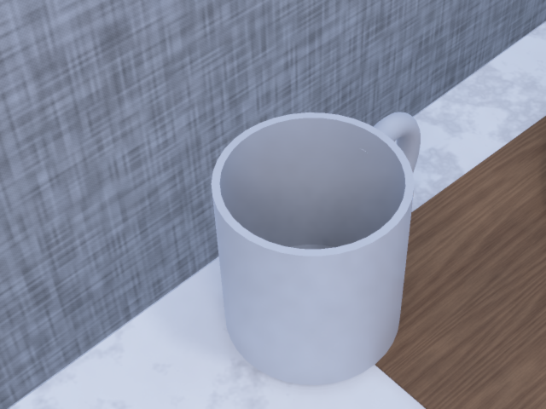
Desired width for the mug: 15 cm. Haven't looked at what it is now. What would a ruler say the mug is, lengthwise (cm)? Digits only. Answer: 10.4
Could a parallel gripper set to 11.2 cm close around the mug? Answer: Yep
